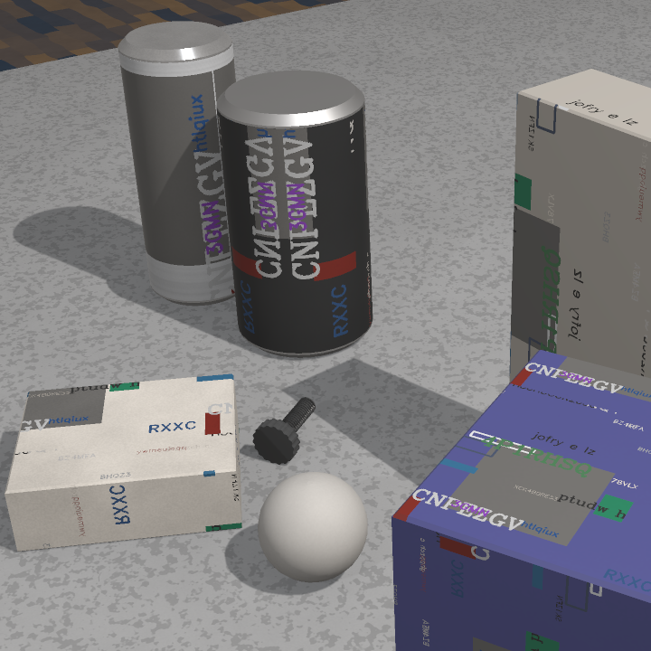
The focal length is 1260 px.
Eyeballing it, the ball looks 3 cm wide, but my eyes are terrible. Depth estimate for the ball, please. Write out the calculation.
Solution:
Actual span ≈ 3.9 cm
Edge pixels: (258, 527), (367, 527)
Span in the image = 367 - 258 = 109 px
Depth = focal length · actual span / span in the image = 1260 · 3.9 / 109 = 45.1 cm
